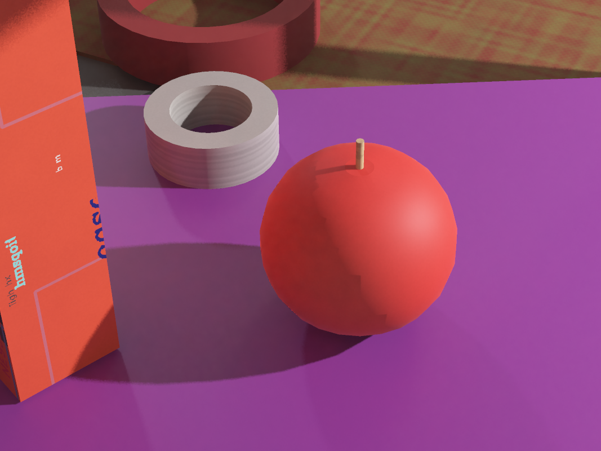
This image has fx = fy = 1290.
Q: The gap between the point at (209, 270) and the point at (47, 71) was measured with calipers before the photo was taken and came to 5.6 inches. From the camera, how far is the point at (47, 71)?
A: 15.5 inches
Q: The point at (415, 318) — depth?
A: 18.5 inches
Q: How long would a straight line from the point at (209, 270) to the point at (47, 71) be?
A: 5.6 inches
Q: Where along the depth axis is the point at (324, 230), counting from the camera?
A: 17.5 inches
